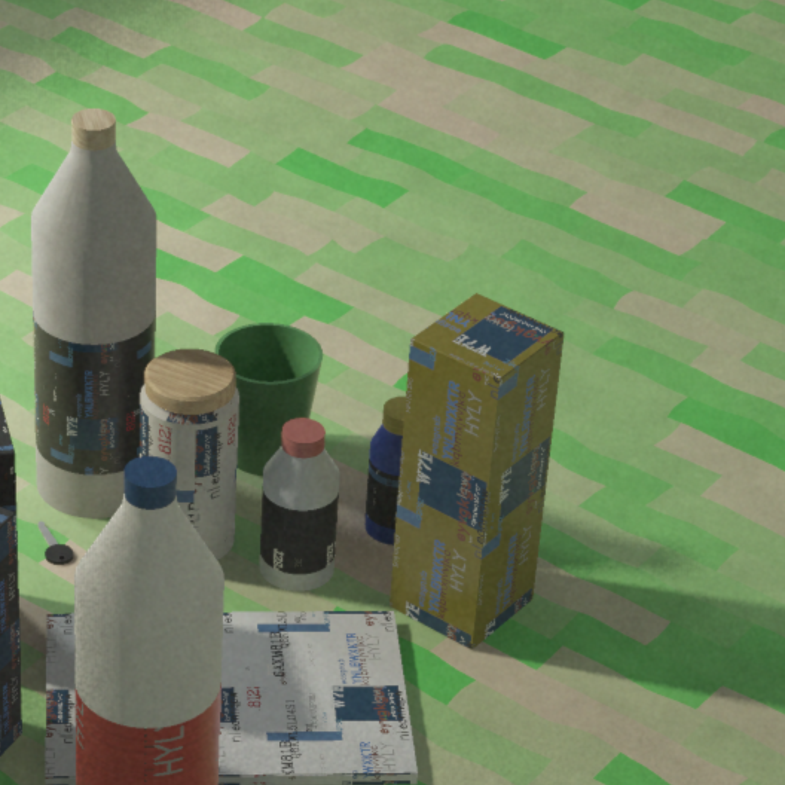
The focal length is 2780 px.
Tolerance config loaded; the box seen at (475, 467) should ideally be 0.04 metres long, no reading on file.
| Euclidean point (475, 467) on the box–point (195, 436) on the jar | 0.2 metres |
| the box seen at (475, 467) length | 0.24 metres |
